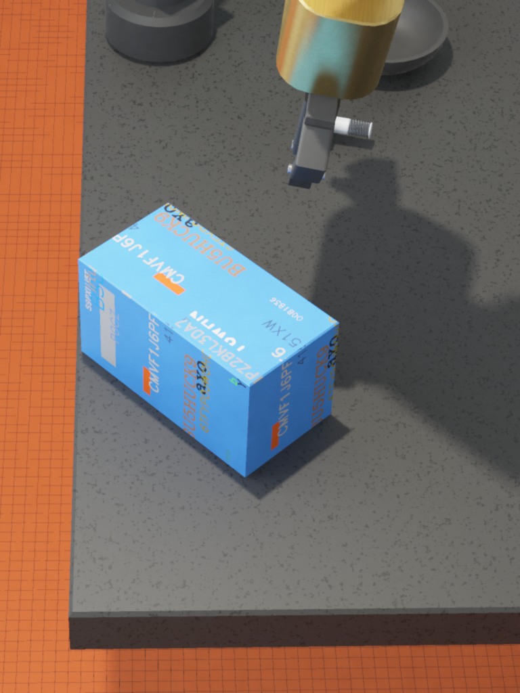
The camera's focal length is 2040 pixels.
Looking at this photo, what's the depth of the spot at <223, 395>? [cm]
101.8cm
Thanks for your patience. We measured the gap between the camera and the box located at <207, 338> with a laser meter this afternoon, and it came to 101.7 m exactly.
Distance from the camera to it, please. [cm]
101.7 m can't be right. It looks like about 101.7cm.
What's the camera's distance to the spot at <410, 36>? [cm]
130.4cm
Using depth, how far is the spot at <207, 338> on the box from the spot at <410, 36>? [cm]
36.7cm
